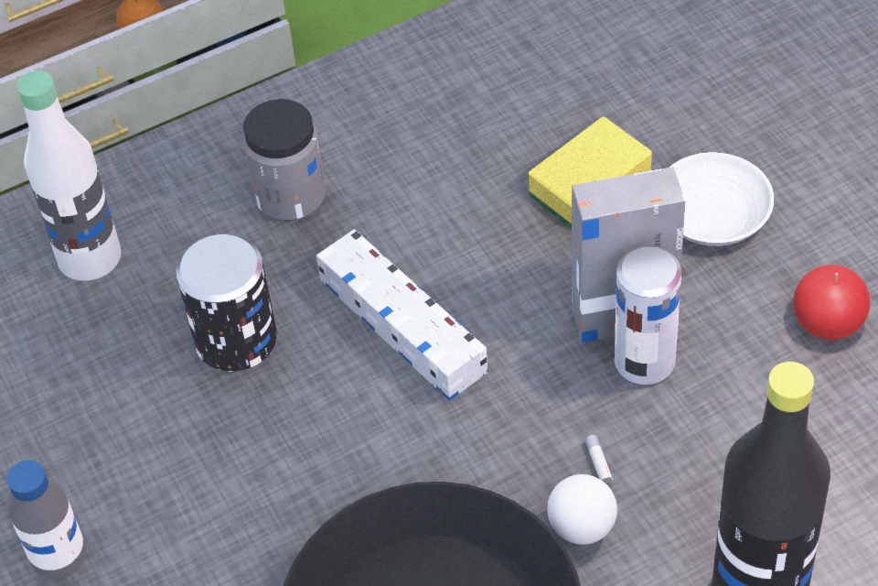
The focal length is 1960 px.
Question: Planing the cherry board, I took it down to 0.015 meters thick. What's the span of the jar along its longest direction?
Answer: 0.11 meters

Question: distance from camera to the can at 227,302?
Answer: 1.65 meters

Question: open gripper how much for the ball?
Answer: 0.05 meters

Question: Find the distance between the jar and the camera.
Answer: 1.77 meters

